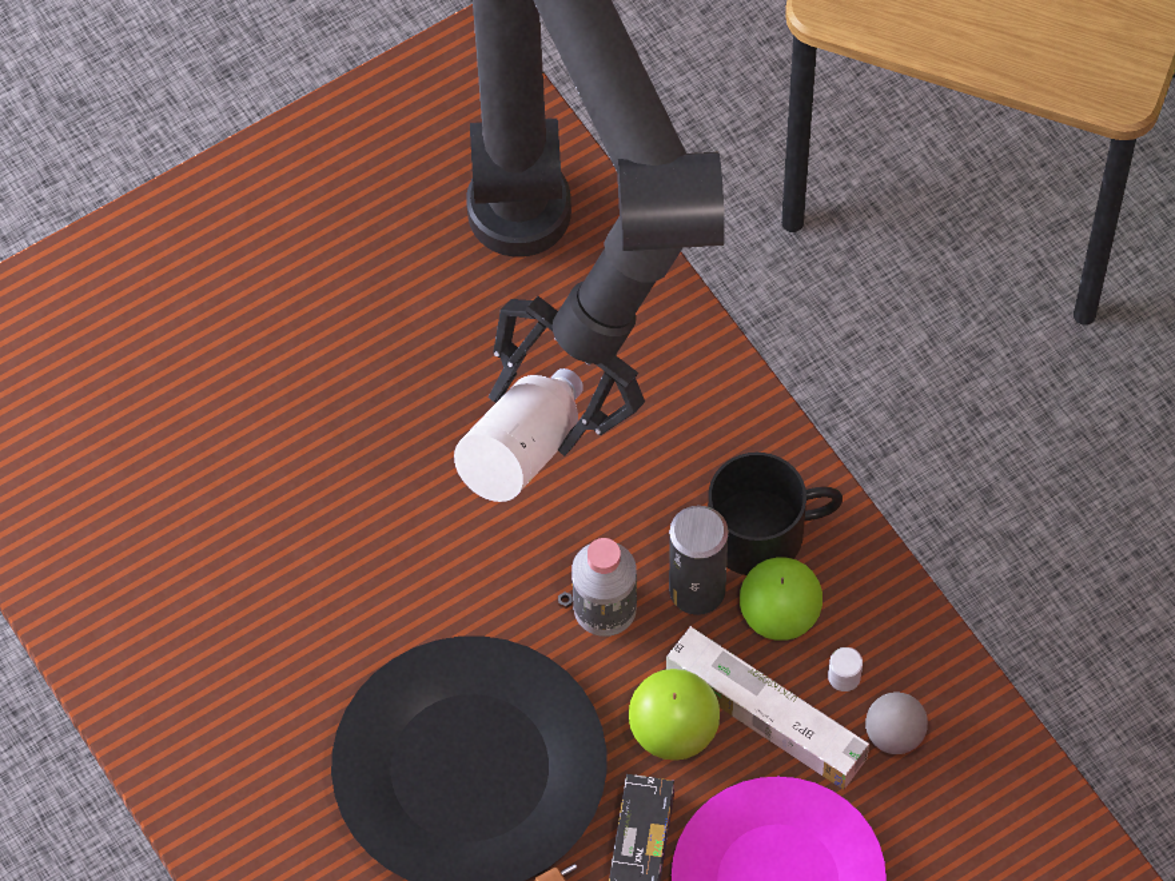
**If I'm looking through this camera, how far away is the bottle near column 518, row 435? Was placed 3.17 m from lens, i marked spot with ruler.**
3.17 m

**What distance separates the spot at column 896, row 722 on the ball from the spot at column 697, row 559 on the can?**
0.23 m

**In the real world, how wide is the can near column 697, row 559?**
0.05 m

